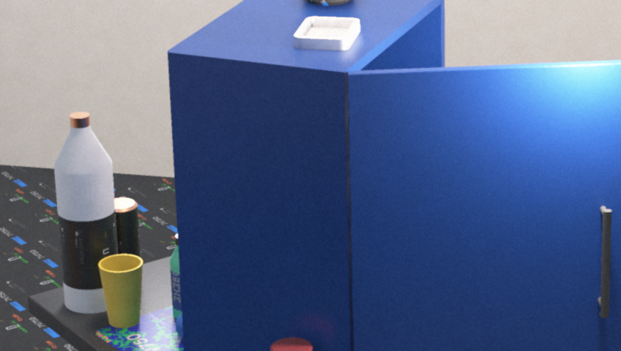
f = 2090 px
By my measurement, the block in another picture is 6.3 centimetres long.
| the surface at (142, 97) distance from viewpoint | 586 centimetres |
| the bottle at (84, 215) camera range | 317 centimetres |
